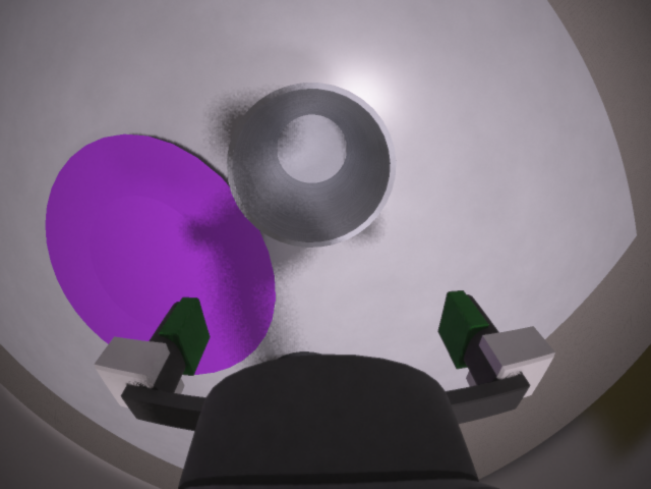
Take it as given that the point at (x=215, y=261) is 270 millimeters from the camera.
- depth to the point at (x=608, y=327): 1650 millimeters
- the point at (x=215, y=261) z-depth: 270 millimeters
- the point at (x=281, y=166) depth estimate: 233 millimeters
